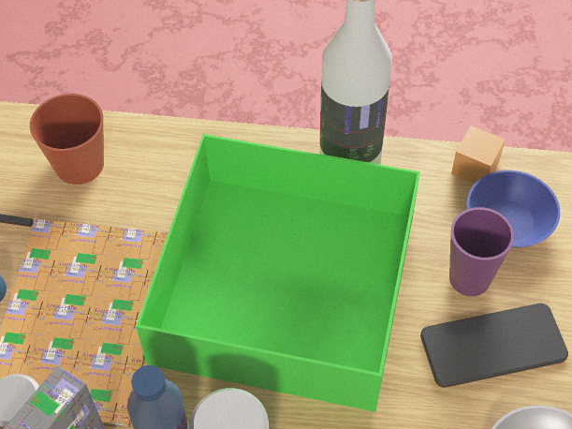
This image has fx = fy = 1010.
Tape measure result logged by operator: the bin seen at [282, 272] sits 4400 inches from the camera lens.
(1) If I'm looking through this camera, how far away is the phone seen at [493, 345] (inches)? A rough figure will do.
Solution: 43 inches.
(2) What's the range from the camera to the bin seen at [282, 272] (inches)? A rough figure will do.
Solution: It looks closer to 46 inches, so I'd double-check that 4400 inches.
